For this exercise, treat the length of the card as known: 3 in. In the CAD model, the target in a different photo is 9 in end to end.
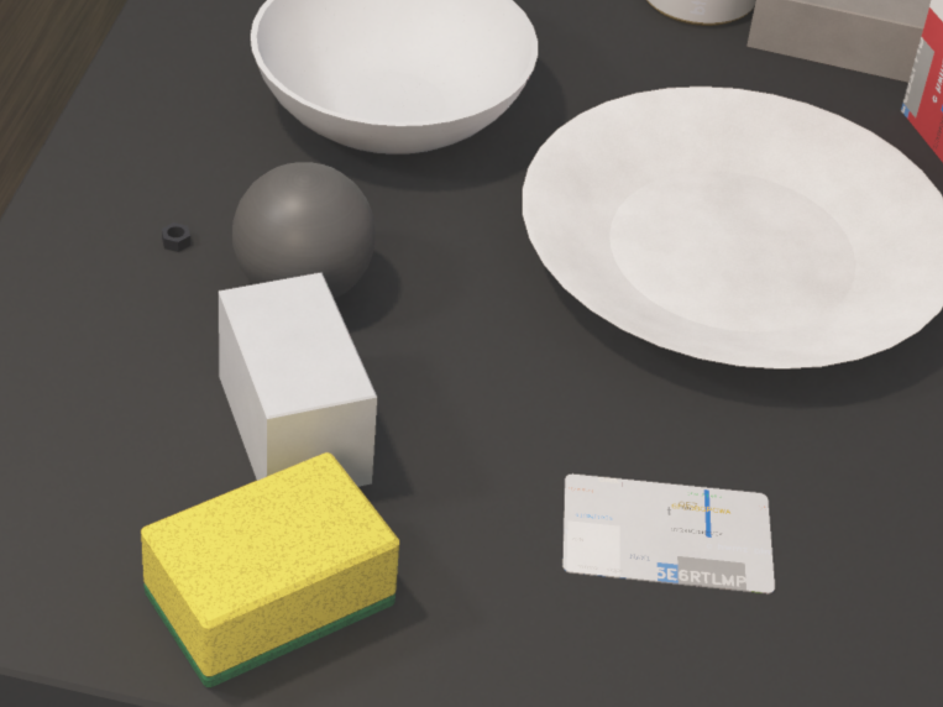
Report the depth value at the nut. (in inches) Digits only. 33
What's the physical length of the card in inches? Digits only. 3
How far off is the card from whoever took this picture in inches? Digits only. 29
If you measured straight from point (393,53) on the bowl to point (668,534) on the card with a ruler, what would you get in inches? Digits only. 12
